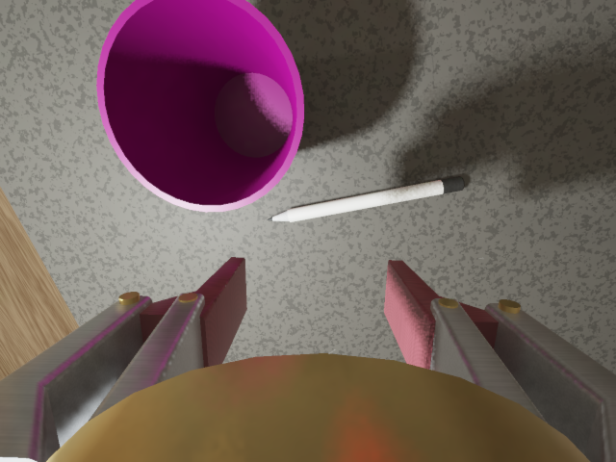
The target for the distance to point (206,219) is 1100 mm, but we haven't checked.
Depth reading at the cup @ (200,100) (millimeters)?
193 mm
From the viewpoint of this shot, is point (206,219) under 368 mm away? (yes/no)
Yes
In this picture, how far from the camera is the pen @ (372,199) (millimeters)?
219 mm
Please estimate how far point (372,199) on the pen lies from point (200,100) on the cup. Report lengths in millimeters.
132 mm
